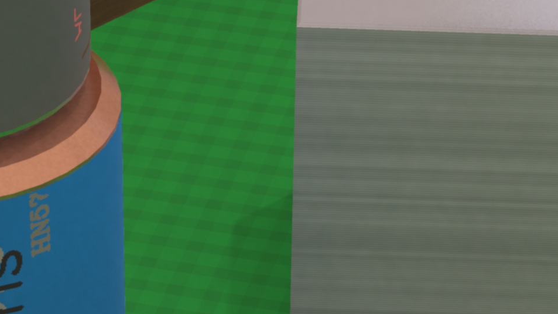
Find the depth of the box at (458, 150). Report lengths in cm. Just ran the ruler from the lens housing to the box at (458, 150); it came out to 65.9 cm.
65.9 cm
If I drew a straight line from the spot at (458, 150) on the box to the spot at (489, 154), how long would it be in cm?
Approximately 0.7 cm
